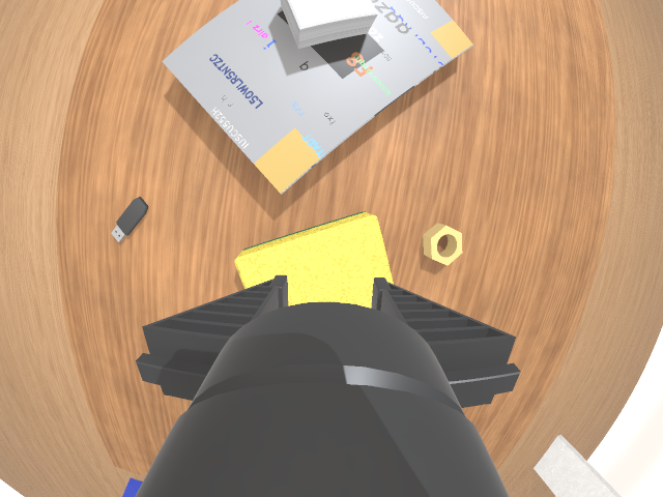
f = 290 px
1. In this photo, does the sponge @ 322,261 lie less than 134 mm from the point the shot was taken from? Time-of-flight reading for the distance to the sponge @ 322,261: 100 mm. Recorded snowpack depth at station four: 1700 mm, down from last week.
yes
